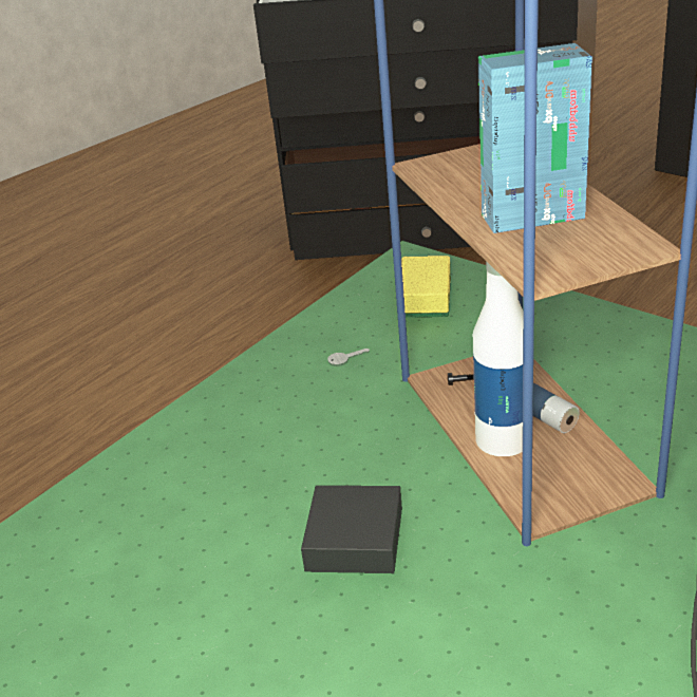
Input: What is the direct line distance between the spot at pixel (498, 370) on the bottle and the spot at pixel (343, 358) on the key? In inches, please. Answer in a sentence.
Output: The spot at pixel (498, 370) on the bottle and the spot at pixel (343, 358) on the key are 11.5 inches apart.
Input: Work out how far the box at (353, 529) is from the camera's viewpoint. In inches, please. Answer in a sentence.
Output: The camera sees the box at (353, 529) at a depth of 38.5 inches.
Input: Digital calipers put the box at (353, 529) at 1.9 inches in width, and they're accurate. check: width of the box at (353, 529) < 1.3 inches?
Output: no
